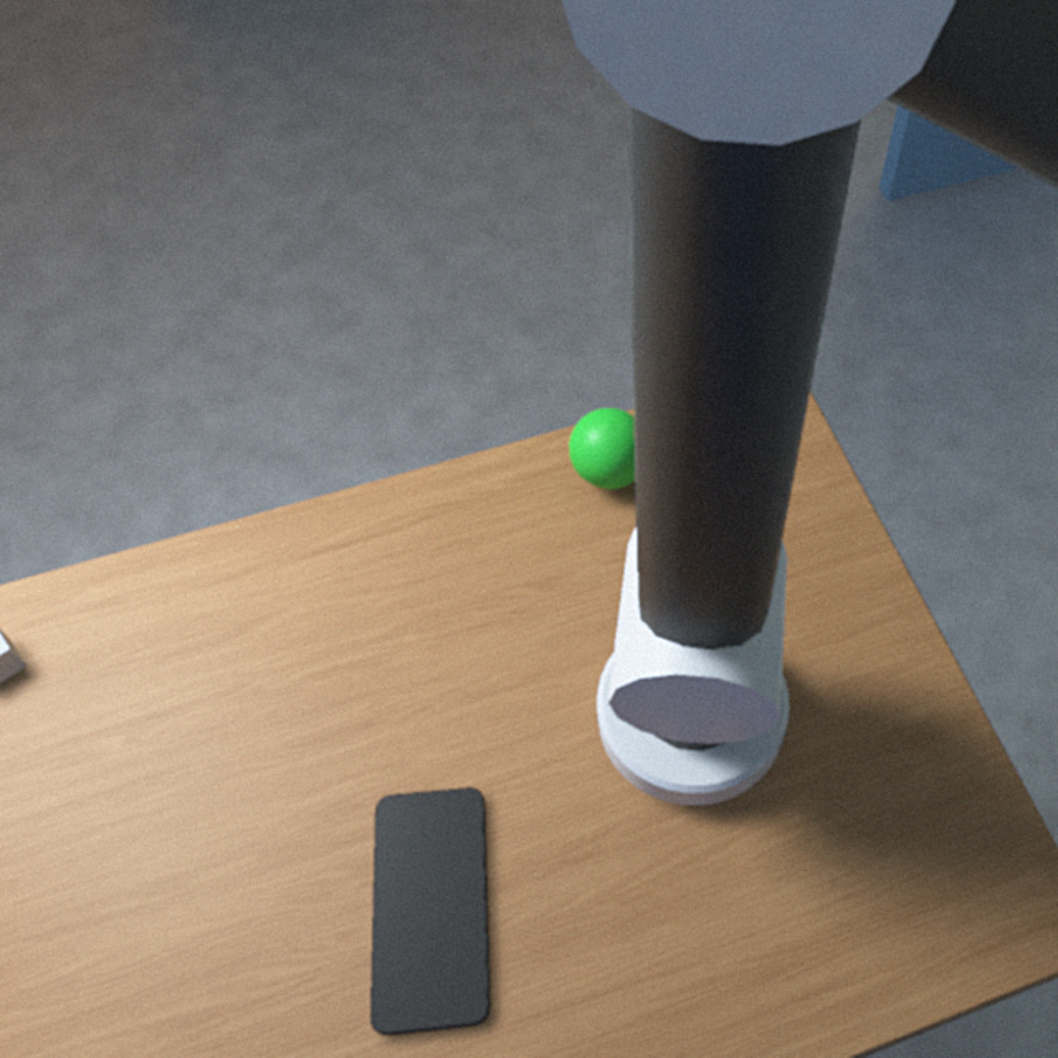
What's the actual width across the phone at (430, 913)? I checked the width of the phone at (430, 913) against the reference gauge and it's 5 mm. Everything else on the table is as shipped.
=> Roughly 77 mm. The 5 mm figure must have the wrong number or unit.
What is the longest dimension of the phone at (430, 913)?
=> approximately 159 mm
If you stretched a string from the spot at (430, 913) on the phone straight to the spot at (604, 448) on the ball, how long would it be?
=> approximately 371 mm
